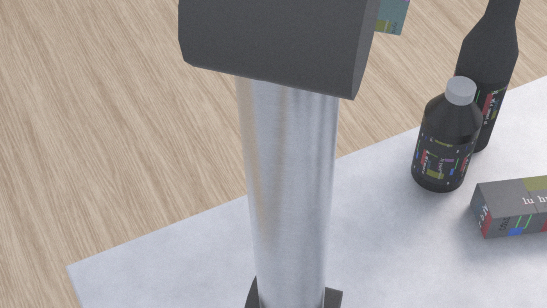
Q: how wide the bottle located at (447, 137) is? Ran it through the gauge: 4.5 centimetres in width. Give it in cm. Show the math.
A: Real size = 4.5 cm (as stated)
Answer: 4.5 cm
